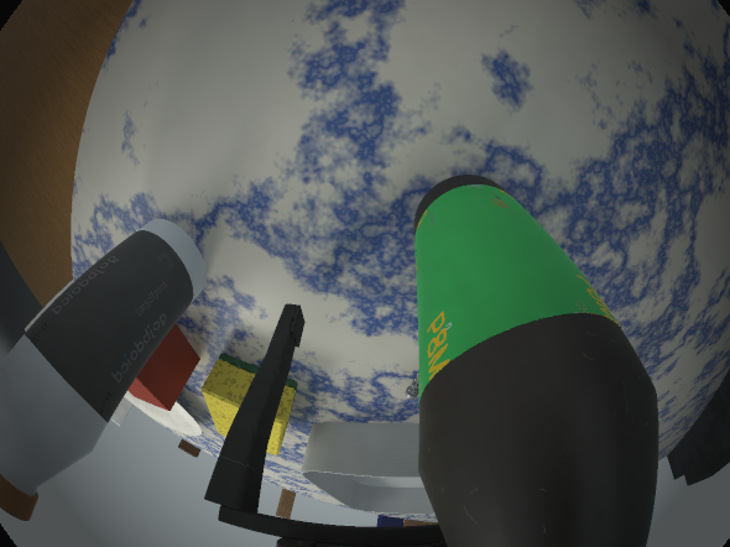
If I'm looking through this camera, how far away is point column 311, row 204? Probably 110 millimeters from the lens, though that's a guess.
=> It's 116 millimeters away.
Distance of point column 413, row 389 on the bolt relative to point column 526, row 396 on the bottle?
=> That's roughly 158 millimeters.
